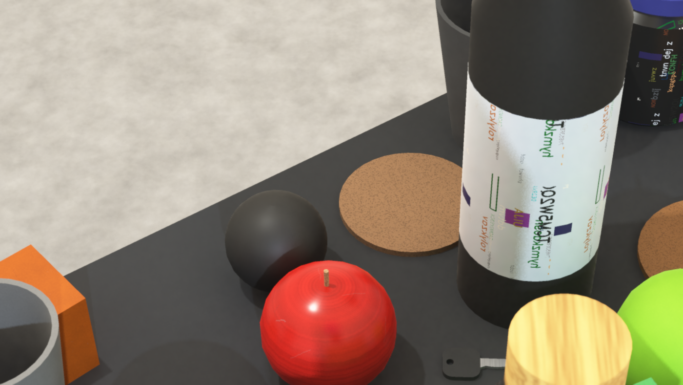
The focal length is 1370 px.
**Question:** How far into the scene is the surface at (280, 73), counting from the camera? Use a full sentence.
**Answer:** The depth of the surface at (280, 73) is 232.4 cm.

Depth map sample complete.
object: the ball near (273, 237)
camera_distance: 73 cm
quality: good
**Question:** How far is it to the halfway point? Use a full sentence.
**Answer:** It works out to 36.5 cm.

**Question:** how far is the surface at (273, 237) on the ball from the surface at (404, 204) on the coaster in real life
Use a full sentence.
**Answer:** The segment joining the surface at (404, 204) on the coaster and the surface at (273, 237) on the ball has a length of 11.2 cm.

